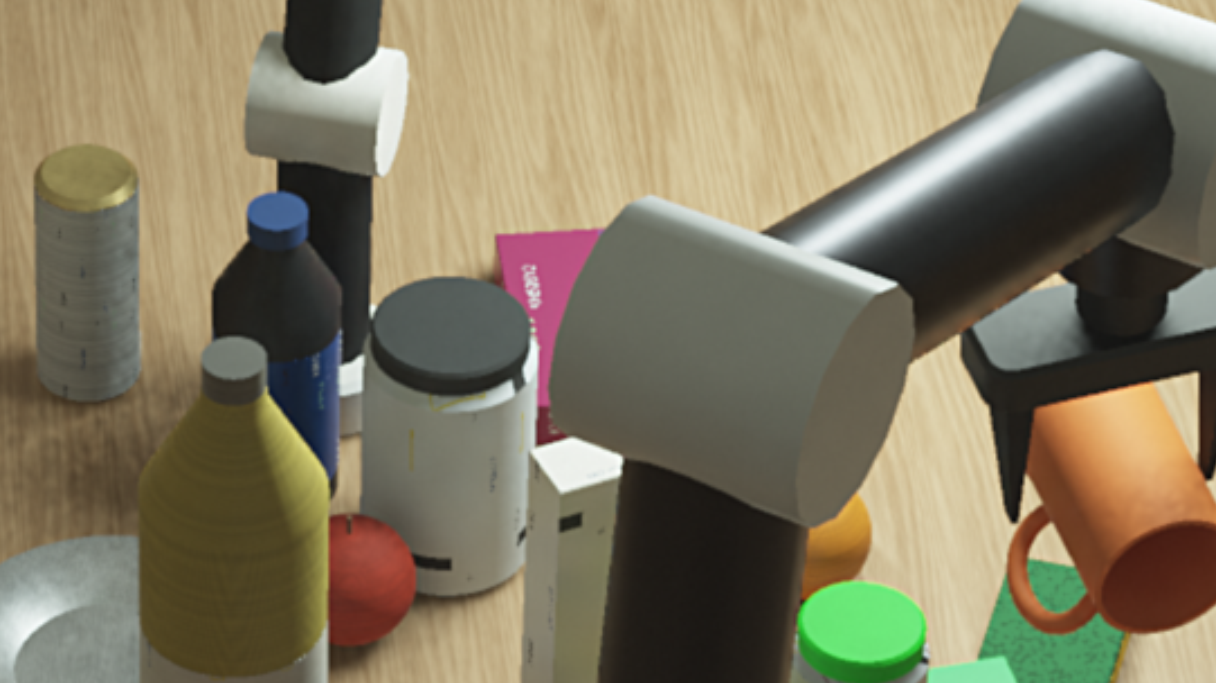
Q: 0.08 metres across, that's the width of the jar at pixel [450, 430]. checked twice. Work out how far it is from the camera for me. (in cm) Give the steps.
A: Physical size = 8.0 cm (from the question)
Edge pixels: (363, 434), (534, 437)
Apparent size = √((534 − 363)² + (437 − 434)²) = 171 px
Focal length ≈ 7790 px
Distance from the camera = focal length × physical size ÷ apparent size = 7790 × 8.0 ÷ 171 = 364.4 cm
